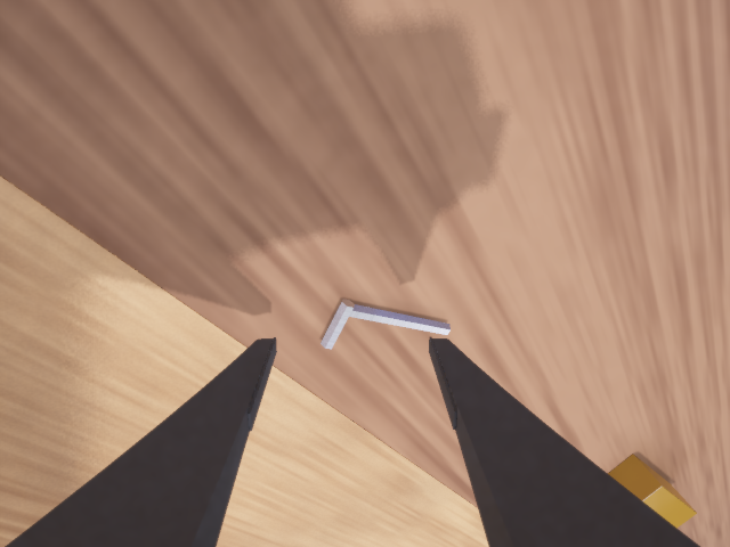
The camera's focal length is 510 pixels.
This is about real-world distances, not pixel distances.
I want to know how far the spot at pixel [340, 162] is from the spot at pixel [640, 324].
15.2 cm
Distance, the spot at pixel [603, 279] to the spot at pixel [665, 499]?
16.1 cm
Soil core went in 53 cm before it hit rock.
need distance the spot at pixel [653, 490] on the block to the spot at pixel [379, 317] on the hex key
20.2 cm
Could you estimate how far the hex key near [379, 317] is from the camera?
15.2 cm
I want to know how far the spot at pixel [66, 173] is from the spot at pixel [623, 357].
21.2 cm
